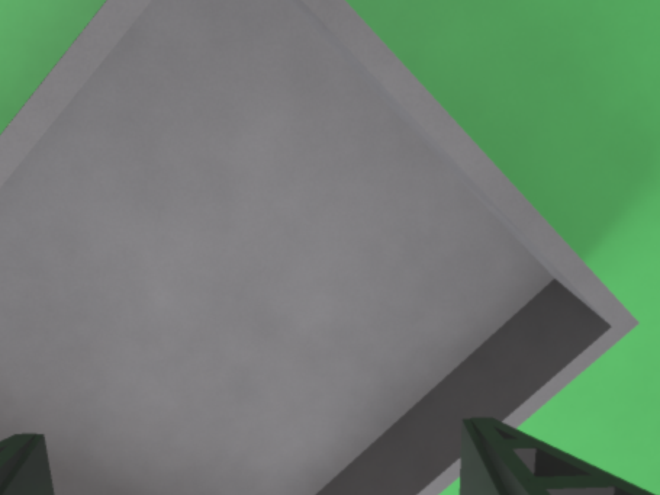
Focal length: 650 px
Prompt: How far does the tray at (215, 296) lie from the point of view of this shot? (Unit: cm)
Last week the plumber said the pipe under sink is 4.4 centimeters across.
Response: about 23 centimeters

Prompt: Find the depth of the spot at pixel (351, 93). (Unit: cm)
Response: about 21.1 centimeters

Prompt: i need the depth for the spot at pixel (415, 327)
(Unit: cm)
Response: about 25.7 centimeters

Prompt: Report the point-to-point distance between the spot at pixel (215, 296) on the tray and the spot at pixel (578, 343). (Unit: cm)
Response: about 13.1 centimeters

